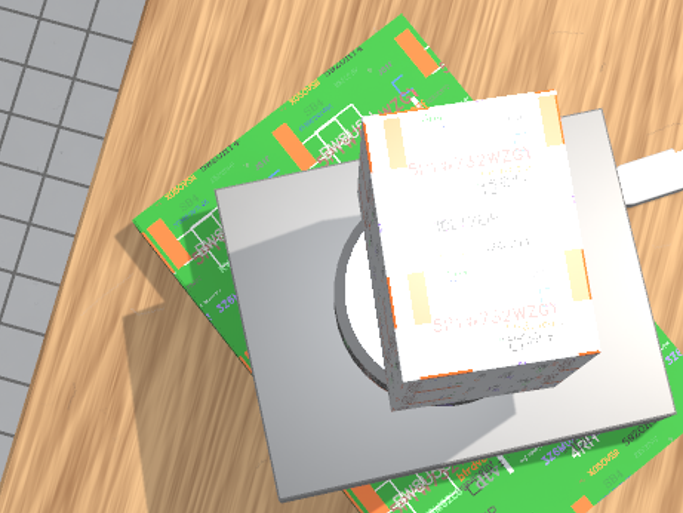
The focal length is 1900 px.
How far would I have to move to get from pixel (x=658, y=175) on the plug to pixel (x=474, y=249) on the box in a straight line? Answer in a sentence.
I'd say 250 millimetres.
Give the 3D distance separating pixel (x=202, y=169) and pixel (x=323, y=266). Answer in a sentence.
It's about 81 millimetres.
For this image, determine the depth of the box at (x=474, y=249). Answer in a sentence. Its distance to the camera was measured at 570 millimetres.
The answer is 570 millimetres.
